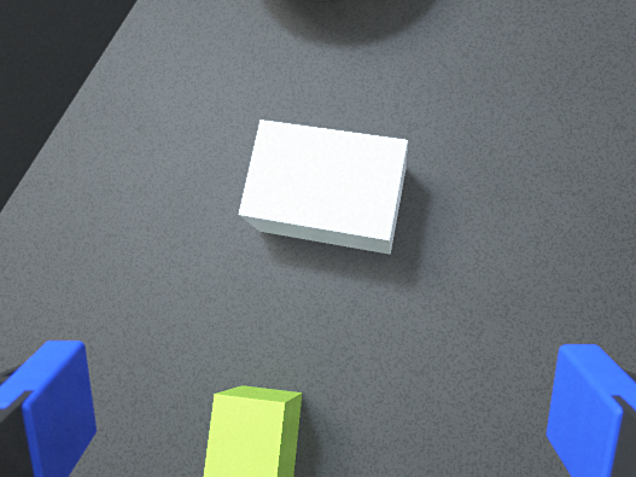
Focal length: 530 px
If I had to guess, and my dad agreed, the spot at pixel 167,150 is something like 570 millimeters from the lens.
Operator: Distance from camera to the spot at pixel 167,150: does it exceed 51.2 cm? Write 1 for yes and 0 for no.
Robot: 0
